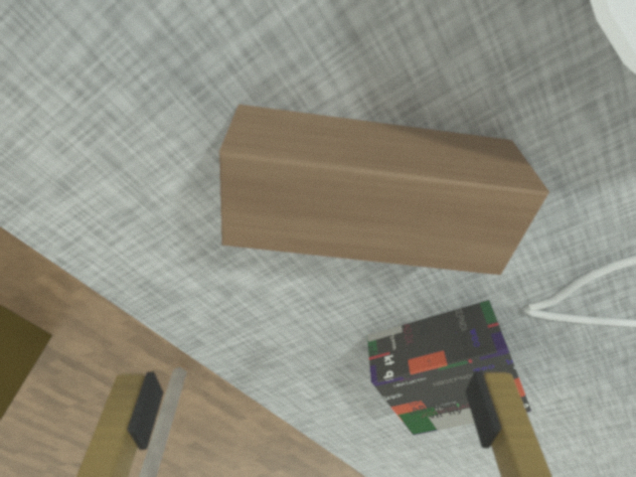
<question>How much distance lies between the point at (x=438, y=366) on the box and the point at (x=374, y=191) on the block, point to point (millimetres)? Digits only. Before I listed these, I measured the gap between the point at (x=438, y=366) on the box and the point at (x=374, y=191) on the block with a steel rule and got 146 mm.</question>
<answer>146</answer>
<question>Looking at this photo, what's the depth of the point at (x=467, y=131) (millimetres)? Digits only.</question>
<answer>201</answer>
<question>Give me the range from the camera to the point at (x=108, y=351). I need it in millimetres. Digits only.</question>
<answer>1931</answer>
